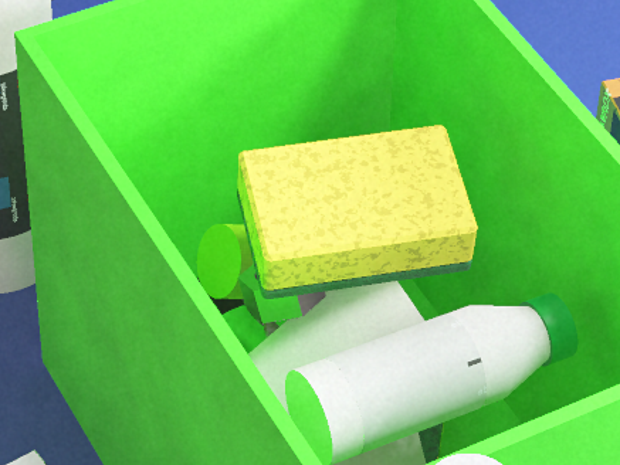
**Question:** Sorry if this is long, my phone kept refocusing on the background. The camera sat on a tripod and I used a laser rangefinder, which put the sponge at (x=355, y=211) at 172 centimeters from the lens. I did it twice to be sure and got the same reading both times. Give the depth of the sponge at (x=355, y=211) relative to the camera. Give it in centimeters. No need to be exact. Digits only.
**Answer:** 172

